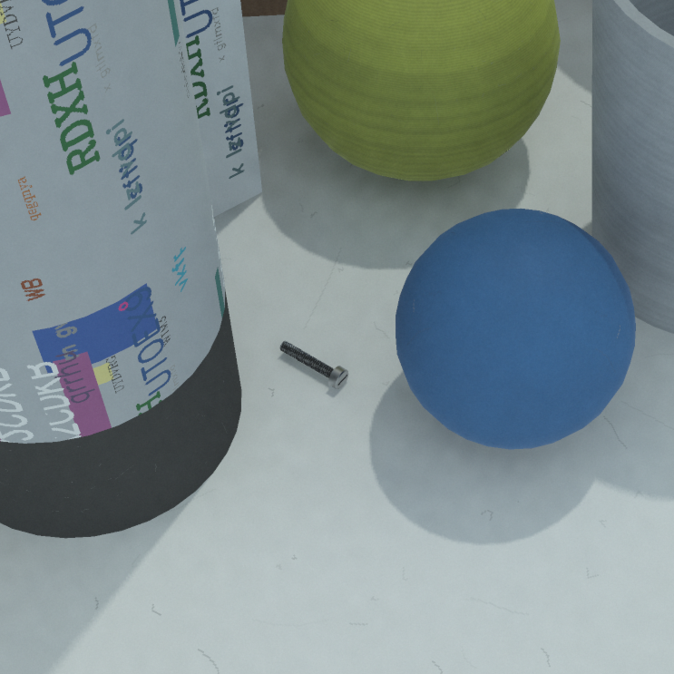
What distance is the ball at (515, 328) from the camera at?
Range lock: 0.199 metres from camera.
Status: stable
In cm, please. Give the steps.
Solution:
Distance ≈ 19.9 cm (as stated)
So the depth is 19.9 cm.
